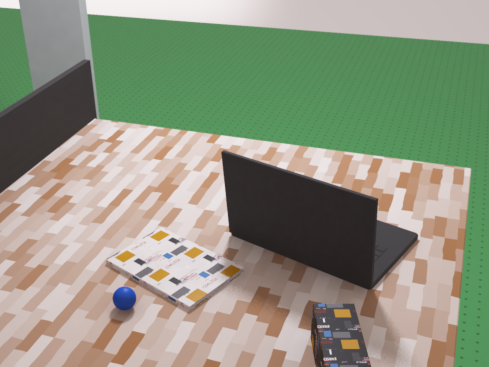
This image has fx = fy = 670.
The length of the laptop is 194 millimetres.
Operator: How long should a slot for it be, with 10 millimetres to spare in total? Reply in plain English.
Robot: That comes to 204 millimetres.
